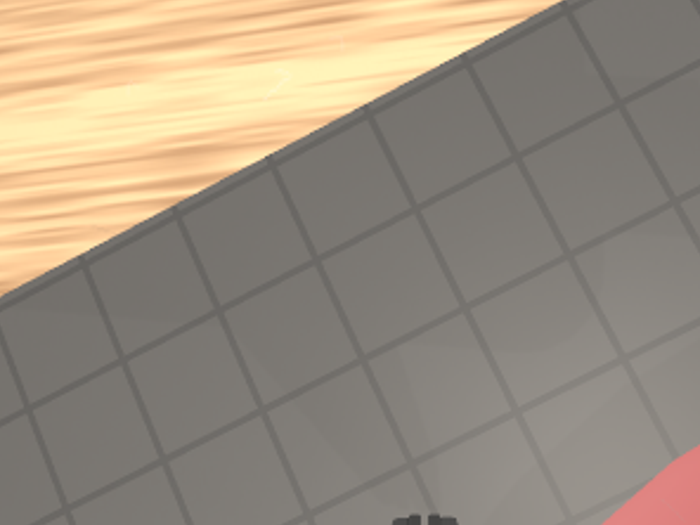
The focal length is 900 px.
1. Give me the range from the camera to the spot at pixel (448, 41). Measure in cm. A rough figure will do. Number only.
15
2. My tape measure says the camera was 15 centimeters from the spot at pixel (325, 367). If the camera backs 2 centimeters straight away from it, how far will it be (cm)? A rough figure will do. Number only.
17
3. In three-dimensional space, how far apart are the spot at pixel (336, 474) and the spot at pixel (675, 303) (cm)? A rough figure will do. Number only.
6
